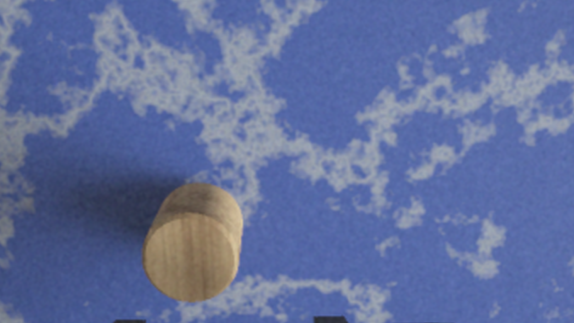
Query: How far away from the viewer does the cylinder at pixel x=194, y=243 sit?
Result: 17 cm
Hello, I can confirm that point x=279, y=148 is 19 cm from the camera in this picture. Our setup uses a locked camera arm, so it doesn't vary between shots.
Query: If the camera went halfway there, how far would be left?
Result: 9.5 cm
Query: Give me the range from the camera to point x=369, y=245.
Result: 20 cm
